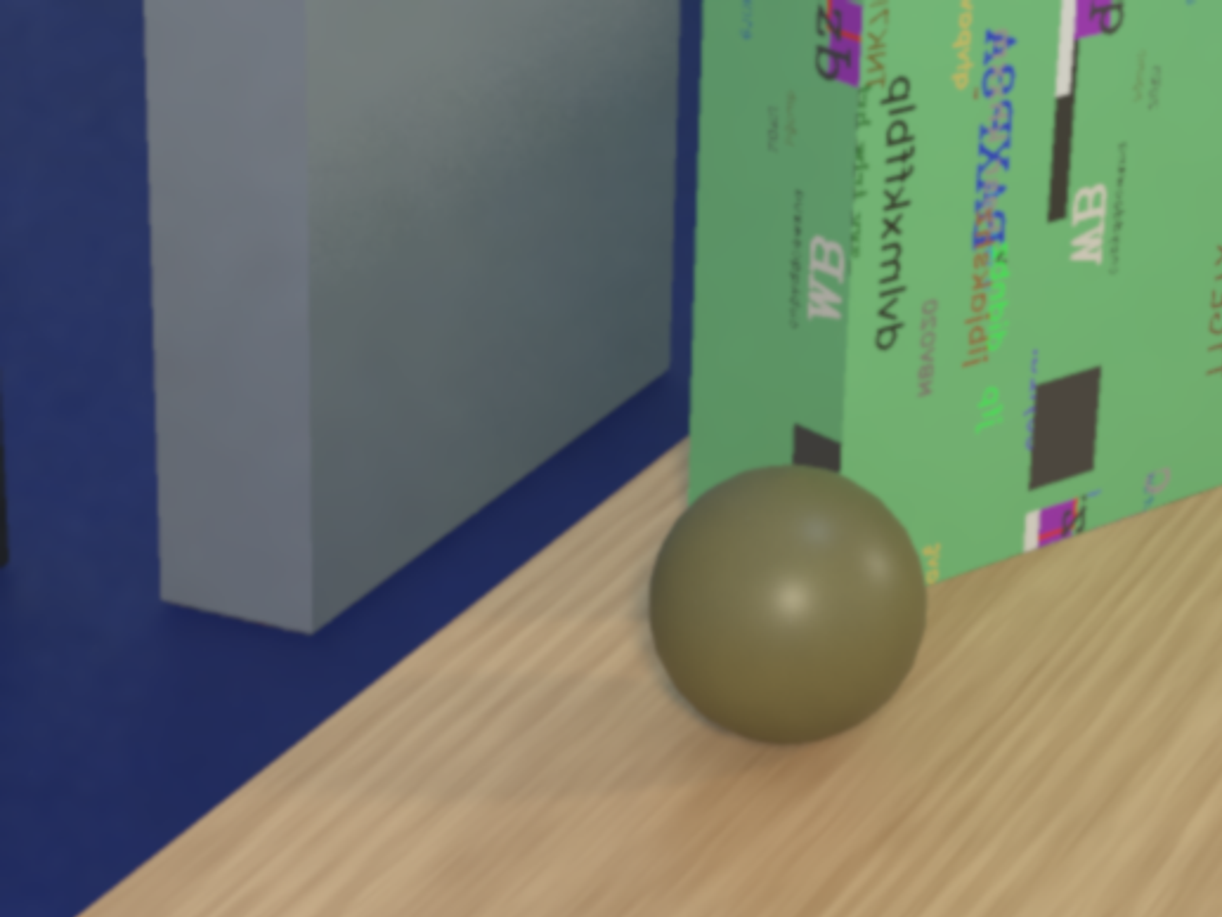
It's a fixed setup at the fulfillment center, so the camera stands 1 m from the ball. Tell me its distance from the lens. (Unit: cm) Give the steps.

Distance from the camera = 100.0 cm (given)
So the depth is 100.0 cm.
